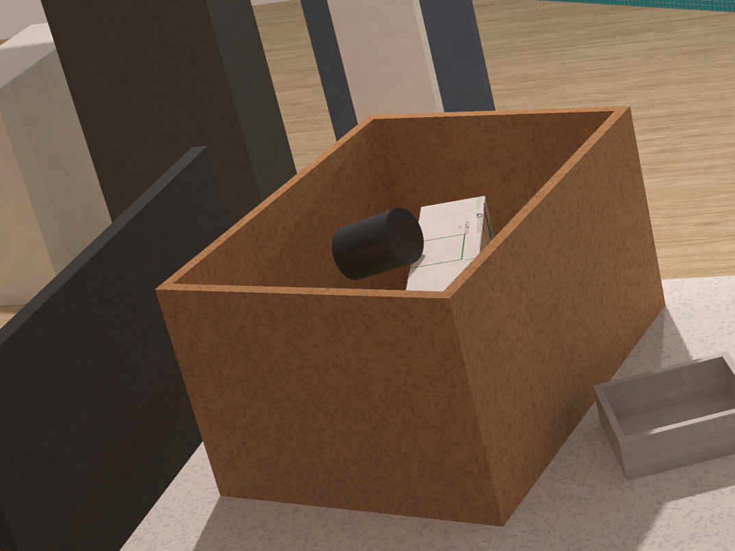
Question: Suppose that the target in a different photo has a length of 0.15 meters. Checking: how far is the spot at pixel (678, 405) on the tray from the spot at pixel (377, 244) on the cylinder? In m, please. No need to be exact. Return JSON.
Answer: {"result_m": 0.3}

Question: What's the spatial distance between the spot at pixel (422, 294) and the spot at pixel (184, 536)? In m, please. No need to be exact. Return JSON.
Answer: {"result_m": 0.4}

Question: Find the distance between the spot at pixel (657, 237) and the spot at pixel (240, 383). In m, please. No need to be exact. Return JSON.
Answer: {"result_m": 2.5}

